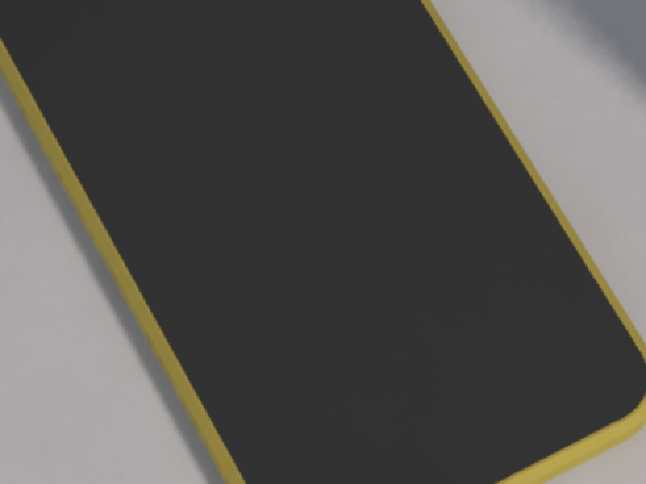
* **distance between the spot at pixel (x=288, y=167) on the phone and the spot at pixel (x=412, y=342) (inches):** 1.5
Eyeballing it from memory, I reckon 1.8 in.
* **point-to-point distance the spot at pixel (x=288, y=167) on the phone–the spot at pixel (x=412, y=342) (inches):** 1.5
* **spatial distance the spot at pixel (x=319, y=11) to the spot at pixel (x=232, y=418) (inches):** 3
